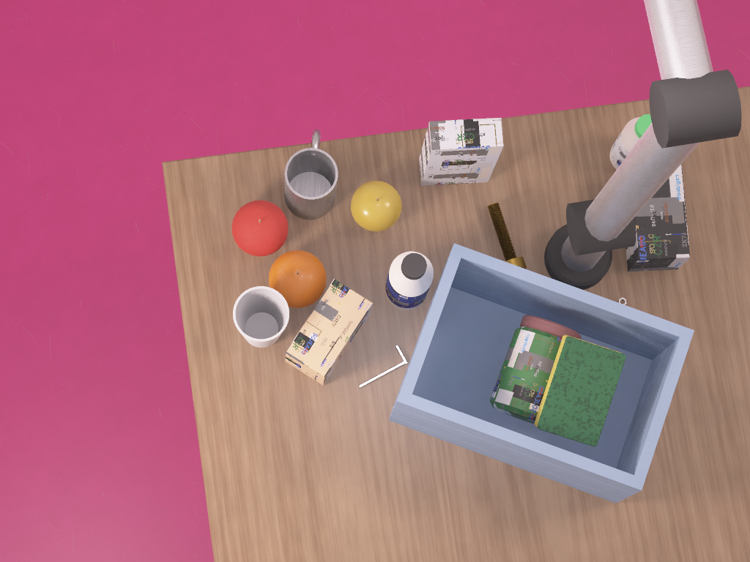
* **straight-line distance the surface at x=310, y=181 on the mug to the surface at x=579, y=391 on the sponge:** 0.5 m
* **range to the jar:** 2.2 m
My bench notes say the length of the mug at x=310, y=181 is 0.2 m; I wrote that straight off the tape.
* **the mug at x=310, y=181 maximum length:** 0.2 m
